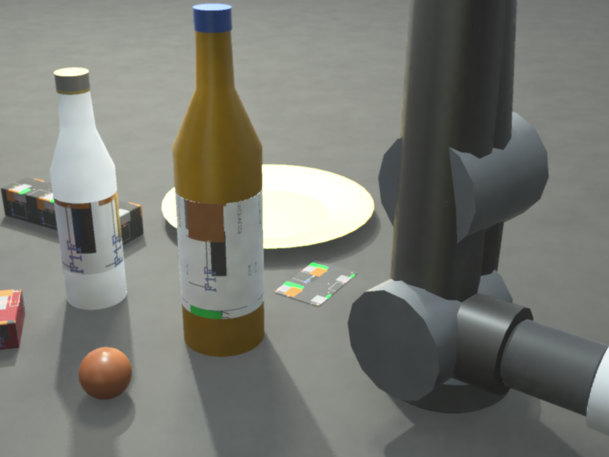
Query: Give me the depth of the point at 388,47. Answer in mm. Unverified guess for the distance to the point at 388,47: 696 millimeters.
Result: 1914 millimeters.
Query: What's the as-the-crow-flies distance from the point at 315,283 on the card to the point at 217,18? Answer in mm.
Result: 326 millimeters.
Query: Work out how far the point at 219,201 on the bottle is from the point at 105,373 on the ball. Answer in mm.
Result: 165 millimeters.
